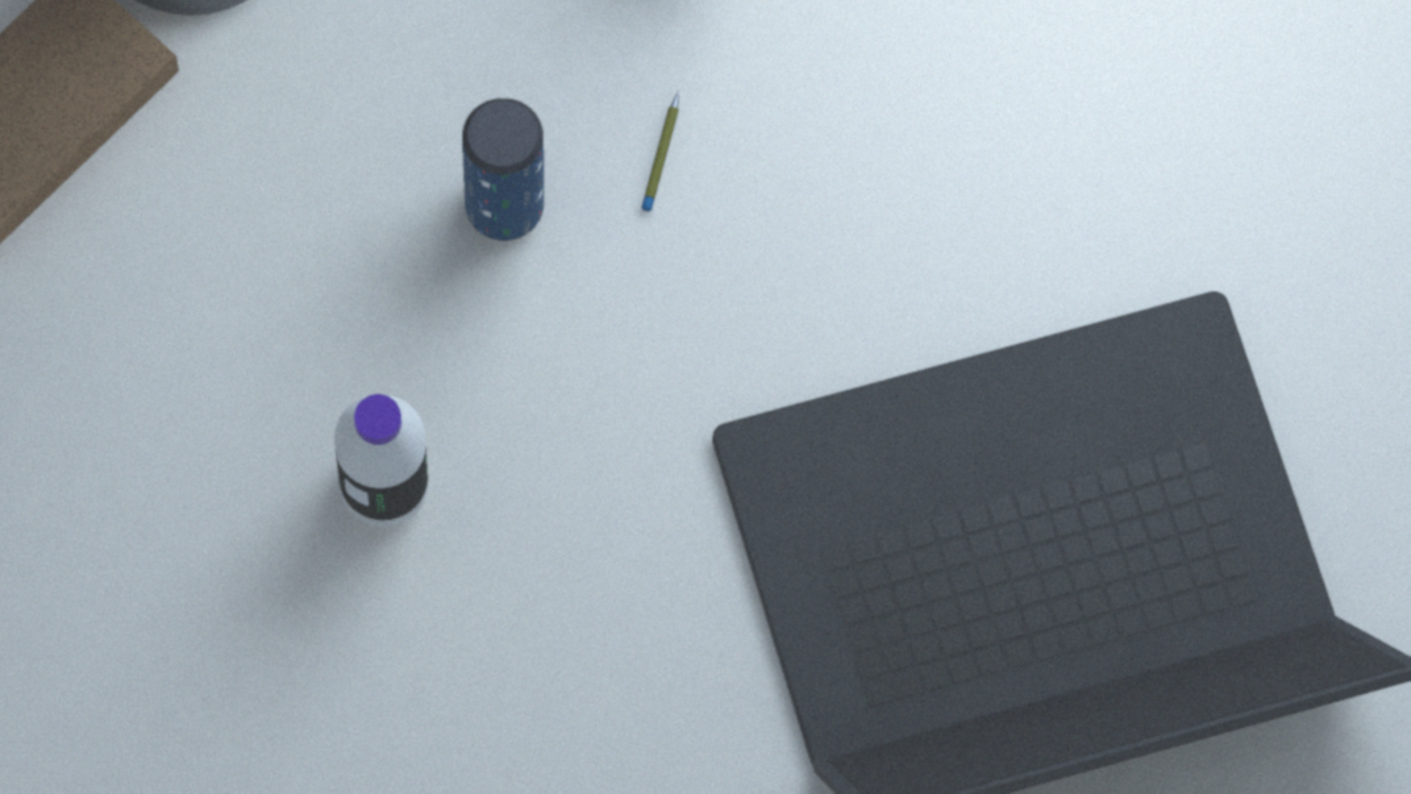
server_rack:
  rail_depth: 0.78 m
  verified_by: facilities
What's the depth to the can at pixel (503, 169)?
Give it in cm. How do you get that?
True size: about 5.1 cm
Opposite edges: (464, 170), (543, 168)
Size in the image = sqrt((543 - 464)^2 + (170 - 168)^2) = 79 px
Focal length: about 5730 px
Distance from the camera = focal length * true size / size in the image = 5730 * 5.1 / 79 = 369.9 cm
